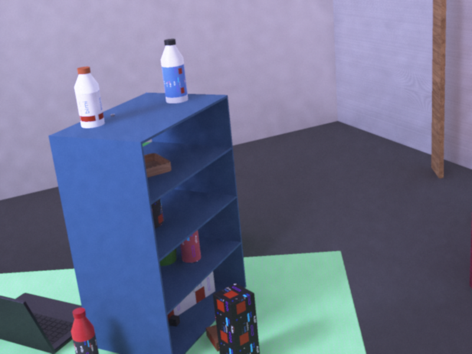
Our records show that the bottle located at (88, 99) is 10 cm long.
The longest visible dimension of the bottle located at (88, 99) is 10 cm.
